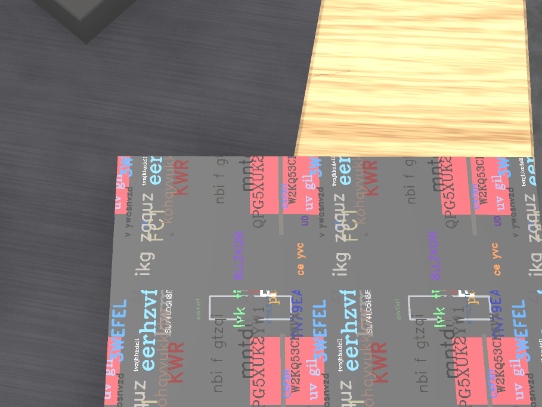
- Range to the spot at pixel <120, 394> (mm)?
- 445 millimeters.
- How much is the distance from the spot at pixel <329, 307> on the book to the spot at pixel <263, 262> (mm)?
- 36 millimeters.
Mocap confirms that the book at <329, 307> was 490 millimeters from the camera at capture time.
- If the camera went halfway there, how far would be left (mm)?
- 245 millimeters.
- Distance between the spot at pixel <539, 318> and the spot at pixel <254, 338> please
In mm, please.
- 132 millimeters.
